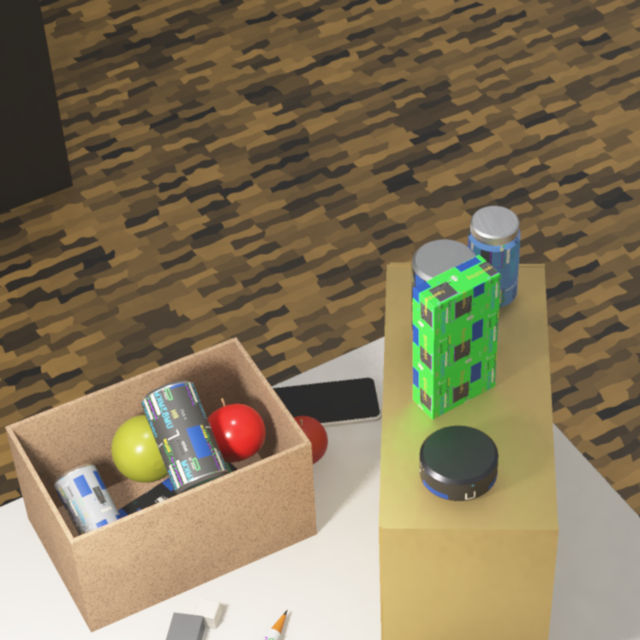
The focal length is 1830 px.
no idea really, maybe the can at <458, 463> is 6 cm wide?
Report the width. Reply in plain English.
The span of the can at <458, 463> from edge to edge is 8 cm.

